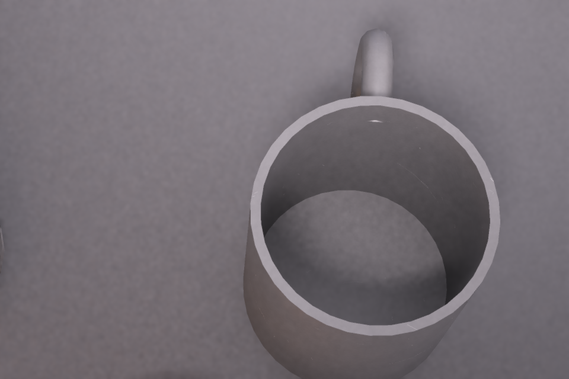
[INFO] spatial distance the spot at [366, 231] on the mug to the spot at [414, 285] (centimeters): 2.5
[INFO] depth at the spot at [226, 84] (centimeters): 54.3
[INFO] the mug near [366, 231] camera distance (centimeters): 52.5
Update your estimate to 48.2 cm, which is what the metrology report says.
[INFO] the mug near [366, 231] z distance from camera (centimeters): 48.2
